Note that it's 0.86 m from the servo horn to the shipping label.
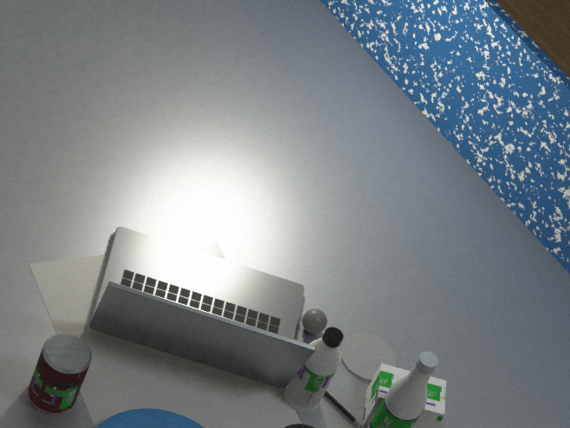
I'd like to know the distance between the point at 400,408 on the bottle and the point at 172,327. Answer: 0.37 m.
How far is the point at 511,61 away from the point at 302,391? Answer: 0.74 m.
